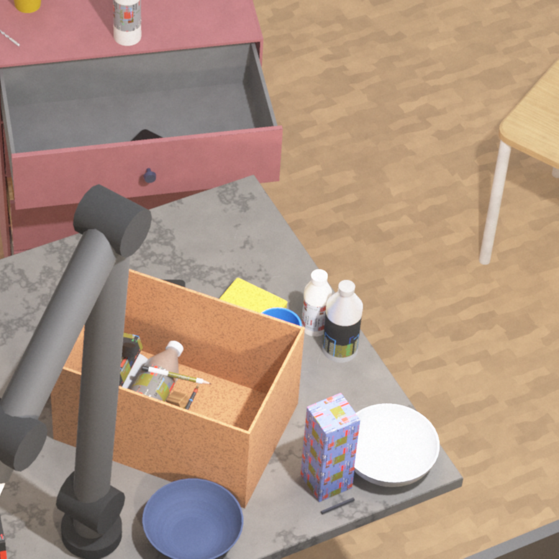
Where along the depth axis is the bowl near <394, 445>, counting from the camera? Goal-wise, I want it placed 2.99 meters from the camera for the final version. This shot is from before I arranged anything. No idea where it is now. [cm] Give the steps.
True size ≈ 14.8 cm
Edges: (358, 444), (438, 447)
Size in the image = √((438 - 358)² + (447 - 444)²) = 80 px
Focal length ≈ 2050 px
Depth = focal length · true size / size in the image = 2050 · 14.8 / 80 = 379.2 cm
